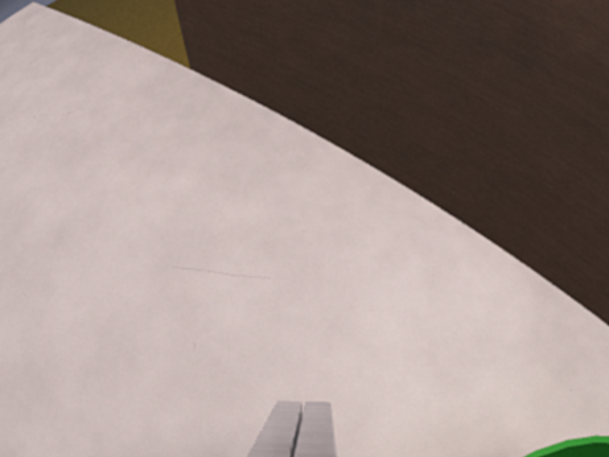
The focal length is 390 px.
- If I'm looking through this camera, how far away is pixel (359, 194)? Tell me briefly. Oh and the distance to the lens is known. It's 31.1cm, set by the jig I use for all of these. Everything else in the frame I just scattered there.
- That's given as 31.1cm.
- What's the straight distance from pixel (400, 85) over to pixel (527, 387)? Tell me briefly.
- I get 64.4cm.
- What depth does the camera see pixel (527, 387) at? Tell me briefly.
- 21.9cm.
